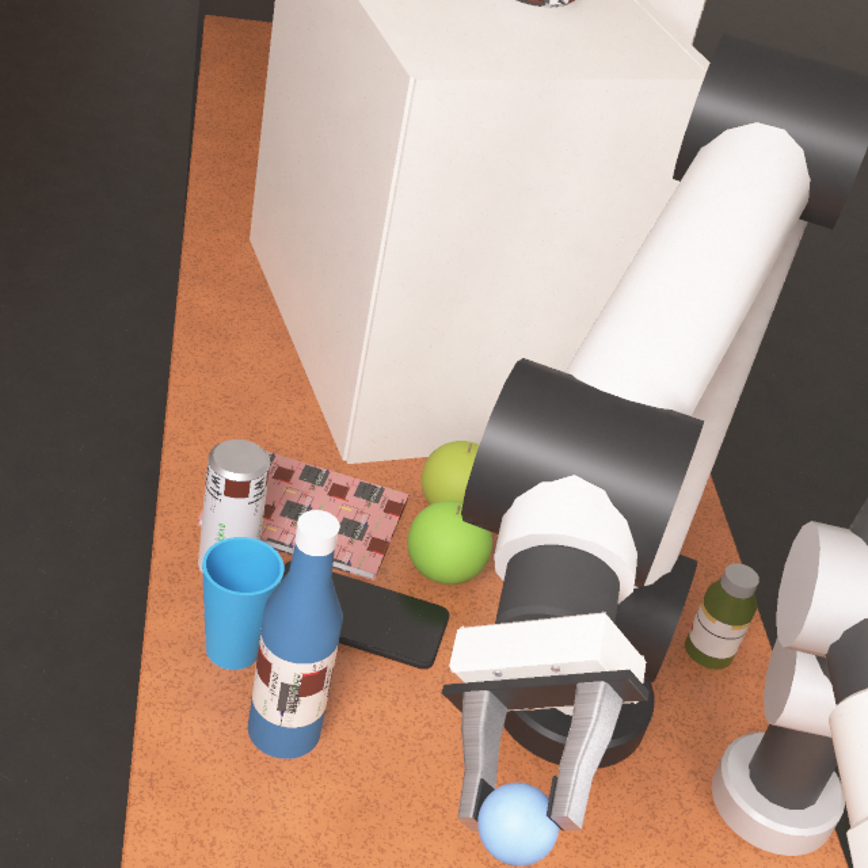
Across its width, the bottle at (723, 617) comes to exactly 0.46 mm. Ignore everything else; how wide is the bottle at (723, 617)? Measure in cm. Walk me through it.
0.46 mm can't be right, so I'll go by the picture.
Depth ≈ 124.6 cm
Endpoints: (701, 605), (748, 626)
Apparent size = √((748 − 701)² + (626 − 605)²) = 51 px
Focal length ≈ 1420 px
True size = depth × apparent size ÷ focal length = 124.6 × 51 ÷ 1420 = 4.5 cm
